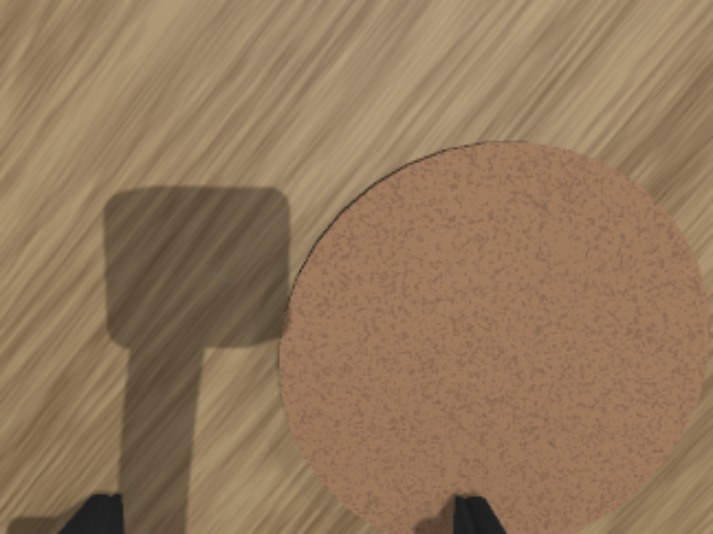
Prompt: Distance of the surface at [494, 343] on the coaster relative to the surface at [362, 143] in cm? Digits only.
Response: 5.1

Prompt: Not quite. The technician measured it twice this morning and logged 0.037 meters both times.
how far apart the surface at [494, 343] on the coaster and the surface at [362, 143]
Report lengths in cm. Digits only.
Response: 3.7

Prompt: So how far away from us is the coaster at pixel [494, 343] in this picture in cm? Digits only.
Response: 9.2

